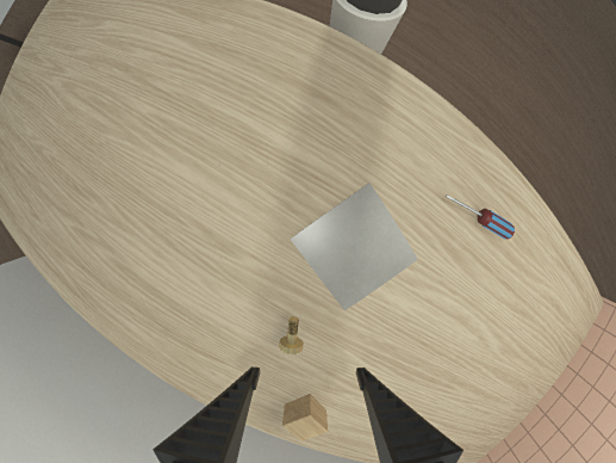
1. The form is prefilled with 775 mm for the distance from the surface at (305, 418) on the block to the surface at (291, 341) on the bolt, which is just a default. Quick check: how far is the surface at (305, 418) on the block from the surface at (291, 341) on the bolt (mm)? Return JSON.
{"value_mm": 111}
